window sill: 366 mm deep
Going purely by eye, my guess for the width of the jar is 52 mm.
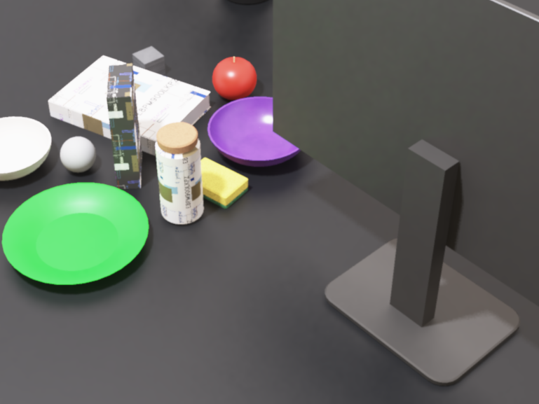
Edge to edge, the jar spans 63 mm.
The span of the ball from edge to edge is 55 mm.
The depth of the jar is 1415 mm.
